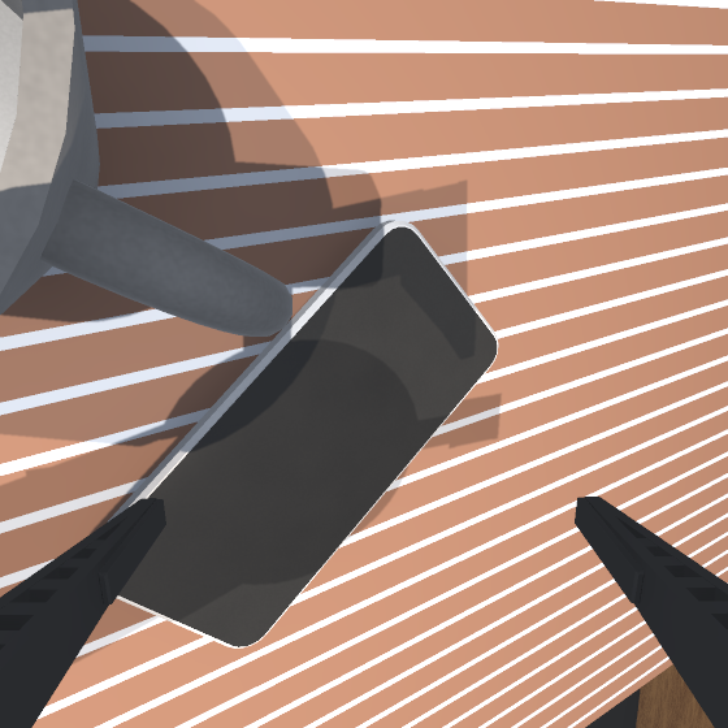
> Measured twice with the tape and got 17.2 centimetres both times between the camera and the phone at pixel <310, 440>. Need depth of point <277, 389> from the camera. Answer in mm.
162 millimetres
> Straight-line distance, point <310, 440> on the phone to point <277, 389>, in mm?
23 millimetres
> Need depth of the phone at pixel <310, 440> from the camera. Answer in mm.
172 millimetres
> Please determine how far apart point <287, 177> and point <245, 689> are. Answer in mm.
194 millimetres
